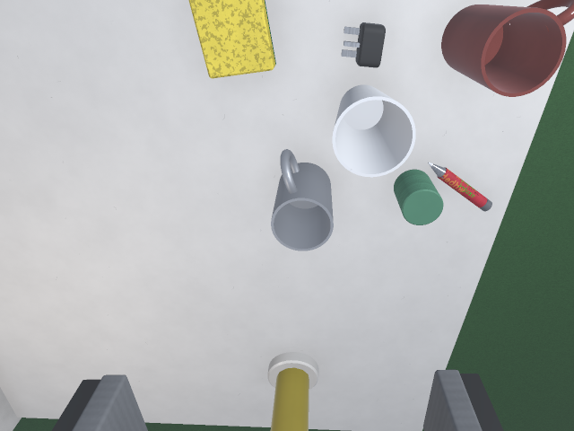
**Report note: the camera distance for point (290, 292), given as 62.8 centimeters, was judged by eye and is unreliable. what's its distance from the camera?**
58.2 centimeters from the camera.

